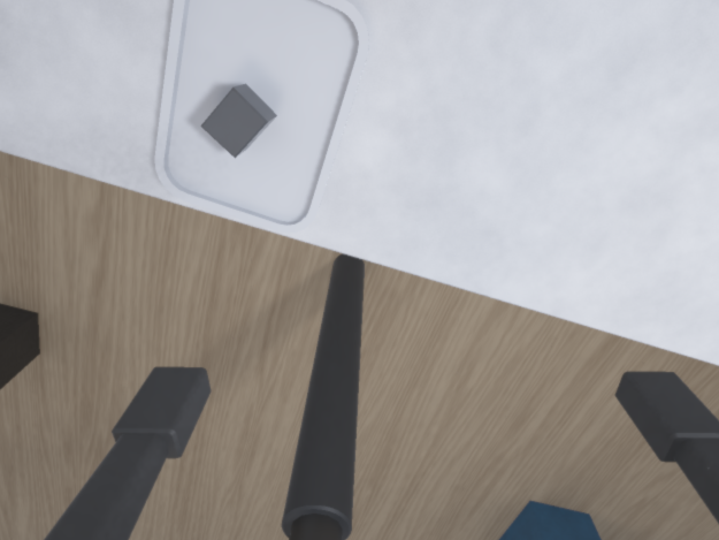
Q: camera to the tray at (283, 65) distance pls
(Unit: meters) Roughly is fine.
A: around 0.31 m
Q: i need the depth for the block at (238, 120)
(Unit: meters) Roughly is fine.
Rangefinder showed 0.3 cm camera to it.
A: About 0.3 m, going by the photo. Is 0.3 cm a typo?
